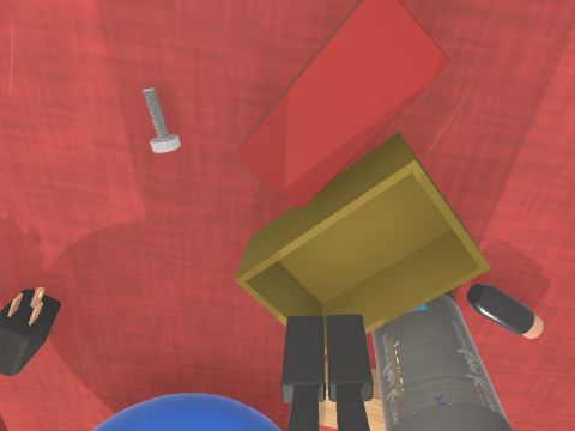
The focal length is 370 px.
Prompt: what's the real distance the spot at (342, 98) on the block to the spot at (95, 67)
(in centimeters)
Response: 13

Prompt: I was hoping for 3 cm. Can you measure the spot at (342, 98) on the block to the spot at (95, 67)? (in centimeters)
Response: 13

